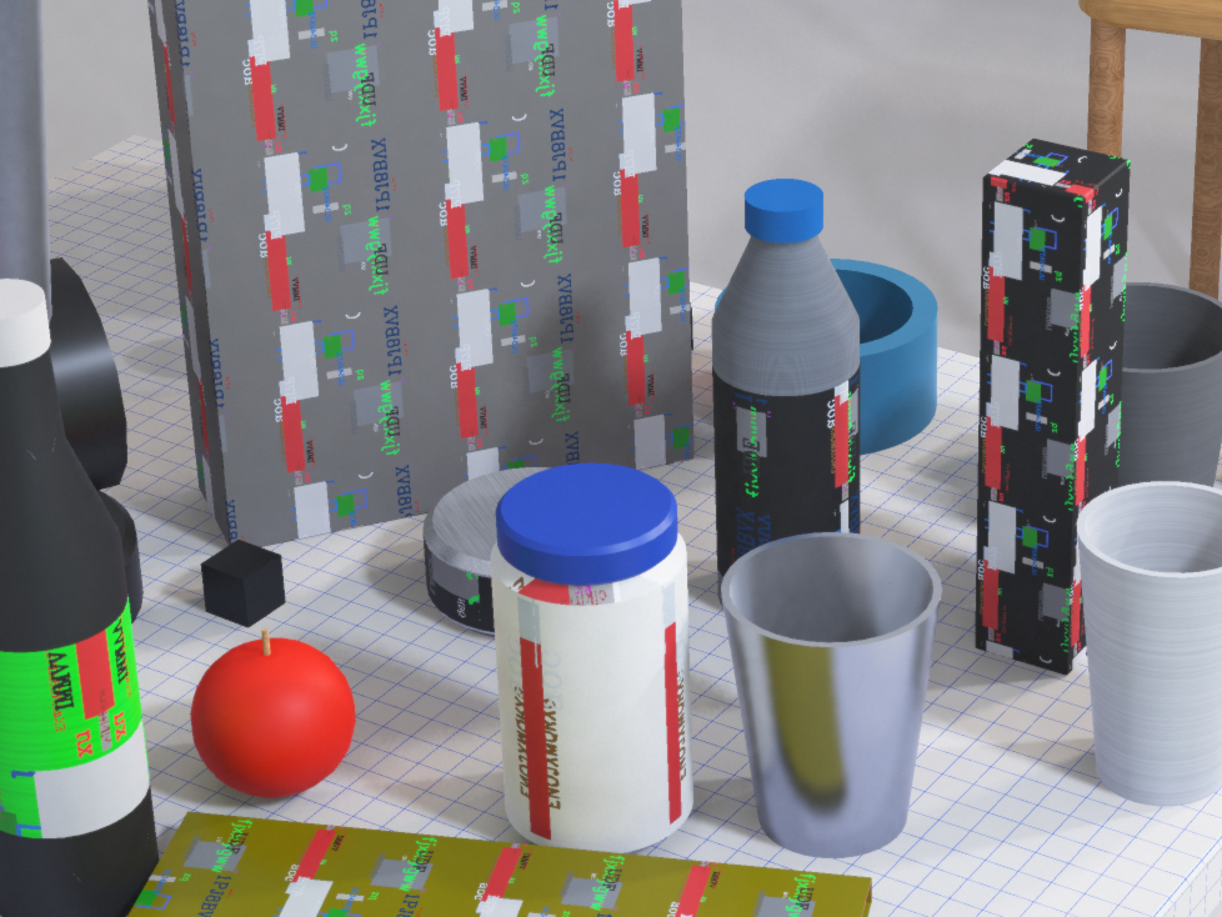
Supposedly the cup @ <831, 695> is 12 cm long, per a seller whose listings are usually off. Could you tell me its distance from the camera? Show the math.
Physical span ~ 11.5 cm
Endpoints: (791, 851), (840, 532)
Apparent span = sqrt((840 - 791)**2 + (851 - 532)**2) = 323 px
Focal length ~ 3520 px
Distance = focal length * physical span / apparent span = 3520 * 11.5 / 323 = 125.3 cm
